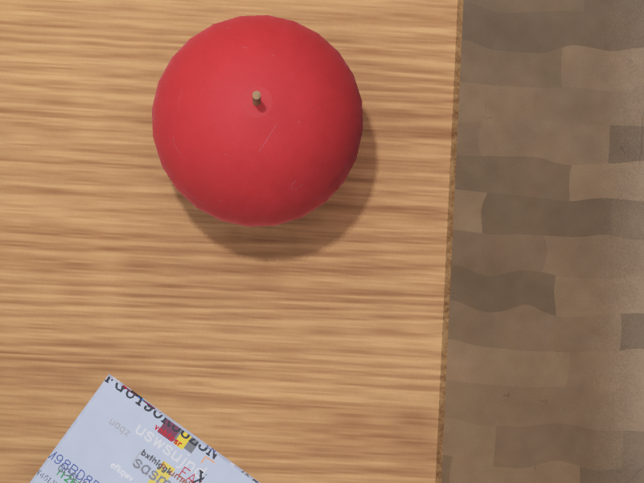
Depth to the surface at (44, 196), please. The surface at (44, 196) has a depth from the camera of 82.8 cm.
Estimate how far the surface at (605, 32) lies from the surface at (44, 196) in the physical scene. The vector from the surface at (44, 196) to the surface at (605, 32) has a length of 92.9 cm.
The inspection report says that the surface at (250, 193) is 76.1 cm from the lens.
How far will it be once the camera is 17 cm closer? That would be 59.1 cm.
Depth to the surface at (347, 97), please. In camera coordinates, the surface at (347, 97) has a depth of 76.8 cm.
